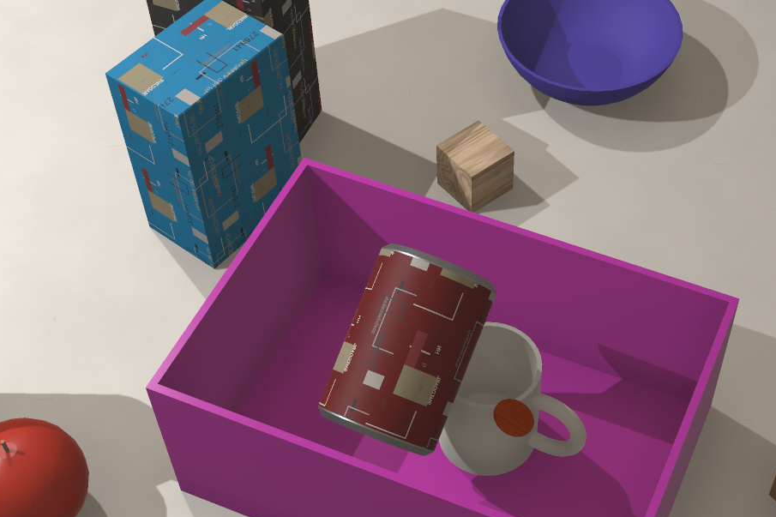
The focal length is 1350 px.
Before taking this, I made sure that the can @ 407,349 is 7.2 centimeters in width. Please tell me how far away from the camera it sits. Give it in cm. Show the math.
Actual size = 7.2 cm (as stated)
Edges: (350, 325), (464, 371)
Size in the image = √((464 - 350)² + (371 - 325)²) = 123 px
Depth = focal length × actual size / size in the image = 1350 × 7.2 / 123 = 79.0 cm
